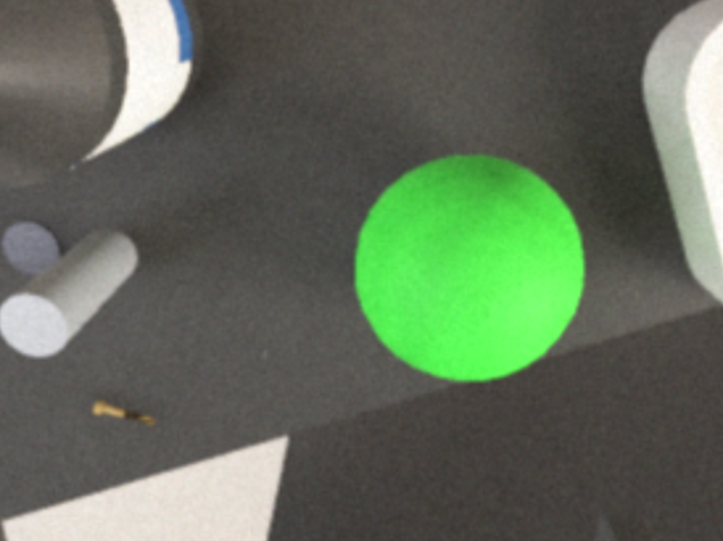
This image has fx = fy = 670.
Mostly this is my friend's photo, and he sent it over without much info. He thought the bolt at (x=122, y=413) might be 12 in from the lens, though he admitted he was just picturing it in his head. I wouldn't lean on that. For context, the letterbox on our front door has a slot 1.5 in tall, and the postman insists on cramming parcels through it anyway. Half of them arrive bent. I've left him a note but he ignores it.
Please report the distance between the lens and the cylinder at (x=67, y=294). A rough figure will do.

7 in

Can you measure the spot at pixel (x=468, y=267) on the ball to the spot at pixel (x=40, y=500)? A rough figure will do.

9 in

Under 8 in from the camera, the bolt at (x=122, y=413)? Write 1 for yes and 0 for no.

0

